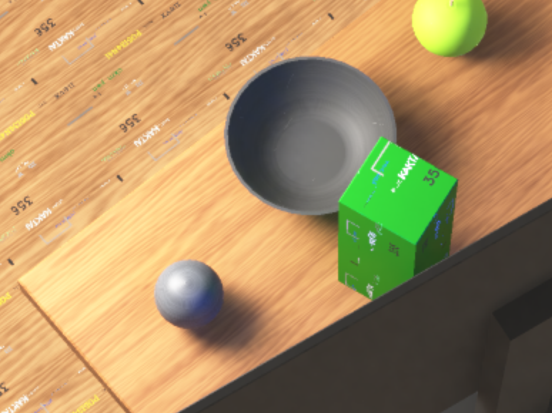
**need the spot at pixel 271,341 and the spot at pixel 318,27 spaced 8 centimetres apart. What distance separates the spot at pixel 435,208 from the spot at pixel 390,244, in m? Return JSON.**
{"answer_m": 0.05}

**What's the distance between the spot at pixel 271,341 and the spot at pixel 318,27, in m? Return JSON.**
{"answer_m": 1.06}

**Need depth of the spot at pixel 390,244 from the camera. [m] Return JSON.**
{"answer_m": 2.07}

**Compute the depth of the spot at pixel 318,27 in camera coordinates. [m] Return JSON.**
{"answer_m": 3.21}

